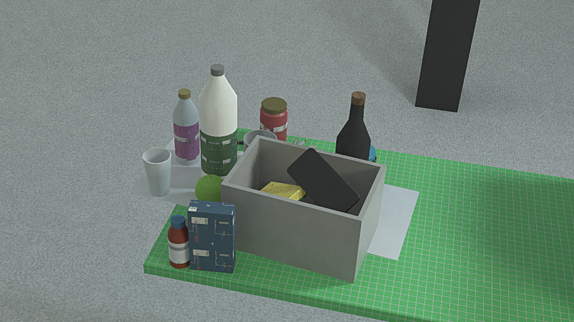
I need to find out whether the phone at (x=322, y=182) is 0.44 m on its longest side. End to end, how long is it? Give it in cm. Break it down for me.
Distance: about 153.7 cm
Endpoints: (297, 158), (348, 210)
Size in the image = sqrt((348 - 297)^2 + (210 - 158)^2) = 73 px
Focal length: about 730 px
Real size = distance * size in the image / focal length = 153.7 * 73 / 730 = 15.4 cm
